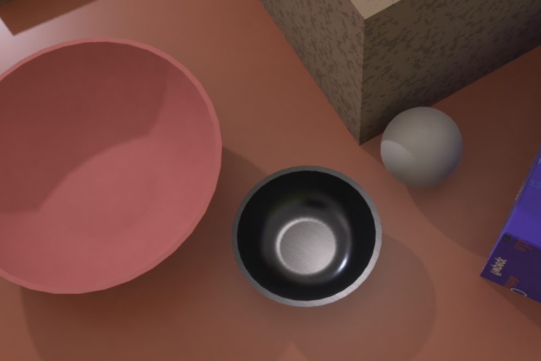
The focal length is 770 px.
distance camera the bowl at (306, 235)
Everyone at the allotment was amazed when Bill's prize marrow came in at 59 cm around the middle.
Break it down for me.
Physical size: about 7.8 cm
Edge pixels: (239, 269), (373, 202)
Size in pixels = sqrt((373 - 239)^2 + (269 - 202)^2) = 150 px
Depth = focal length * physical size / size in pixels = 770 * 7.8 / 150 = 40.0 cm
